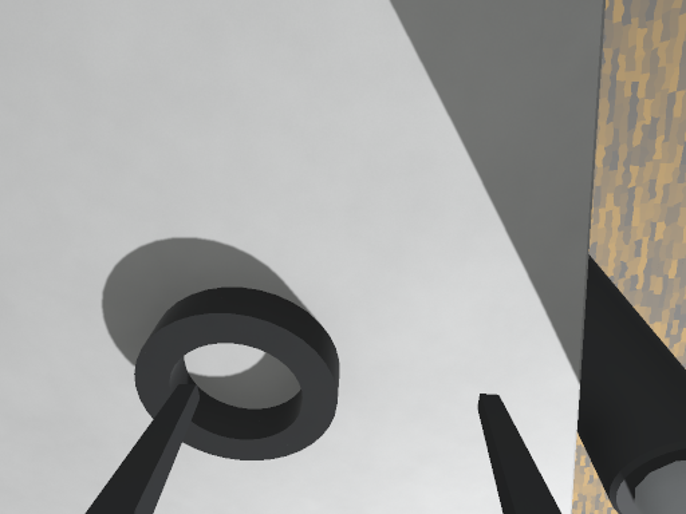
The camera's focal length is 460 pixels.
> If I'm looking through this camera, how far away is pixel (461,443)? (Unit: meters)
Measured from the camera, pixel (461,443) is 0.311 m away.
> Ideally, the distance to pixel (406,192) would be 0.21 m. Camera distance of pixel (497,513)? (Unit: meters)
In camera coordinates, pixel (497,513) has a depth of 0.347 m.
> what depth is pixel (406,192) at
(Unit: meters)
The depth of pixel (406,192) is 0.224 m.
